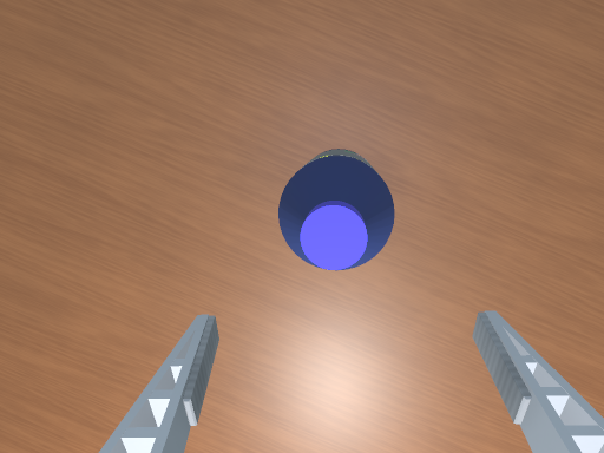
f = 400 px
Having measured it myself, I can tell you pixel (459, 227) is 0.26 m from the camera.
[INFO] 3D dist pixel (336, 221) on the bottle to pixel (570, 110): 0.192 m
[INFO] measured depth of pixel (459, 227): 0.26 m
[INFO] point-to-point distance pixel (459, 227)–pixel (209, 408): 0.23 m
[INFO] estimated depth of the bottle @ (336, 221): 0.135 m
